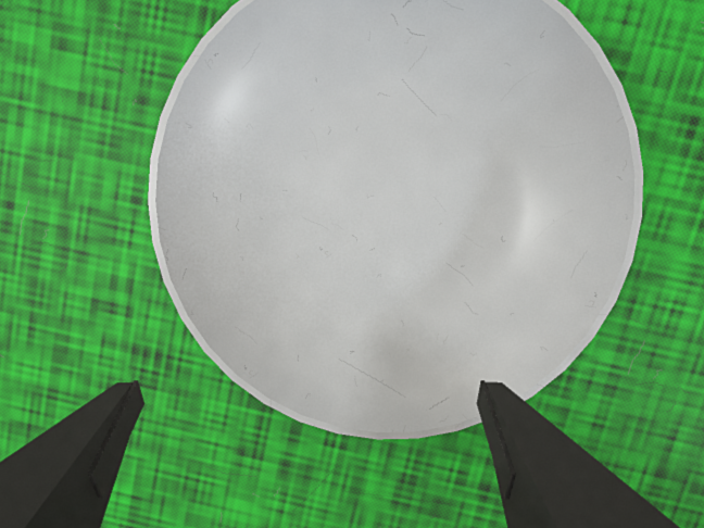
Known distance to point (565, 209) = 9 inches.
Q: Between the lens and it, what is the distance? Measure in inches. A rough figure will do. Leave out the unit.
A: 9
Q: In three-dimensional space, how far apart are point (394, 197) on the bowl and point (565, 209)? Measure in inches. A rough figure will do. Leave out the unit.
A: 3
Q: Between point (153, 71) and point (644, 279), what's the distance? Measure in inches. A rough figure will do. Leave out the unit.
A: 10
